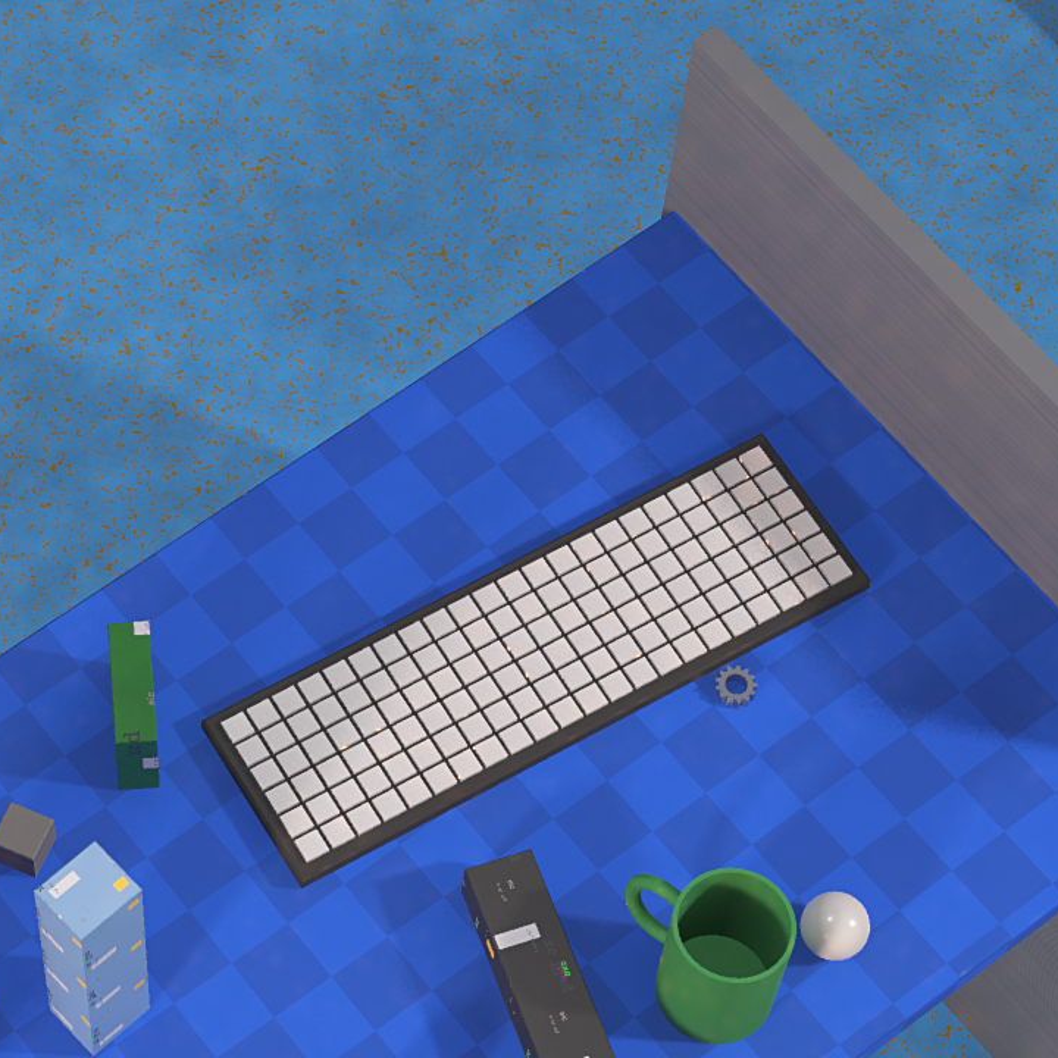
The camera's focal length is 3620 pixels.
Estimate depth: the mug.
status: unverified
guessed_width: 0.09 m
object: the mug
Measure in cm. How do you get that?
Real span ≈ 8.6 cm
Opposite edges: (659, 967), (795, 924)
Span in the image = √((795 - 659)² + (967 - 924)²) = 143 px
Depth = focal length × real span / span in the image = 3620 × 8.6 / 143 = 217.7 cm
